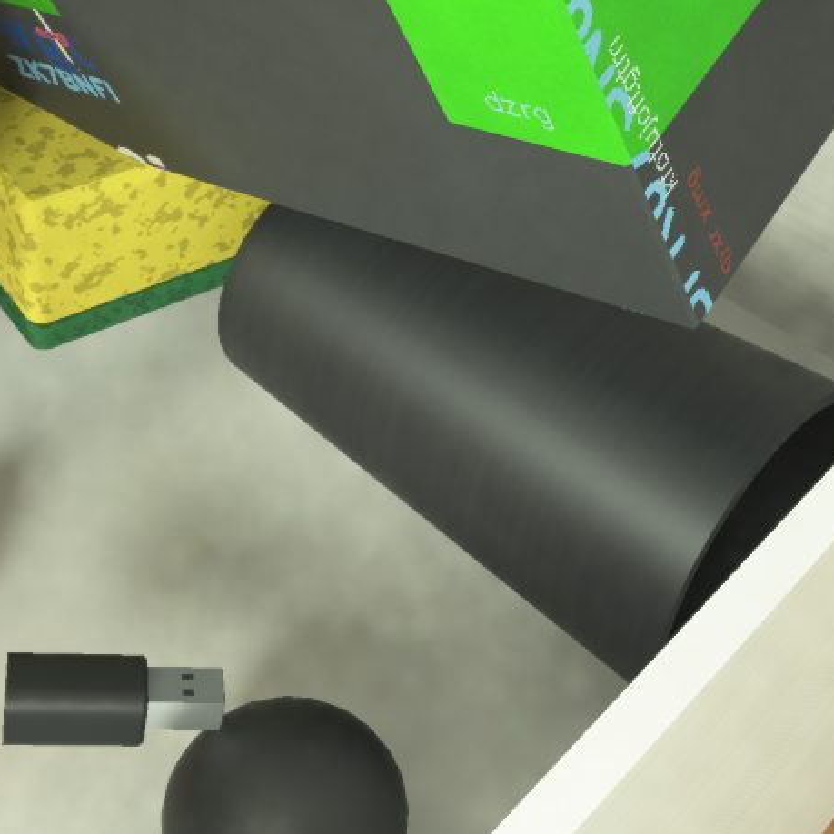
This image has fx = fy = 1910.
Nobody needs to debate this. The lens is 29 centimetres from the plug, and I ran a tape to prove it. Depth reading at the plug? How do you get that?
Distance from the camera ≈ 29.0 cm (as stated)
There's nothing to calculate: the depth is 29.0 cm.
